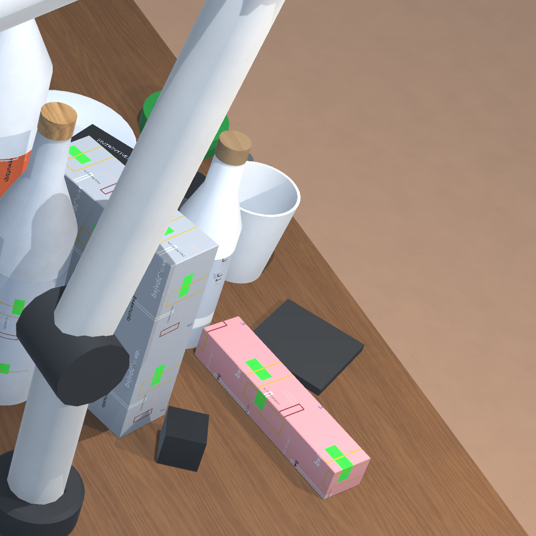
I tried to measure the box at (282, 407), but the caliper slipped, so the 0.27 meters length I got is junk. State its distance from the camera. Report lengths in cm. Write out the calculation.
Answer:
Physical size: about 20.5 cm
Opposite edges: (210, 326), (353, 486)
Size in the image = sqrt((353 - 210)^2 + (486 - 326)^2) = 215 px
Focal length: about 1750 px
Depth = focal length * physical size / size in the image = 1750 * 20.5 / 215 = 166.9 cm
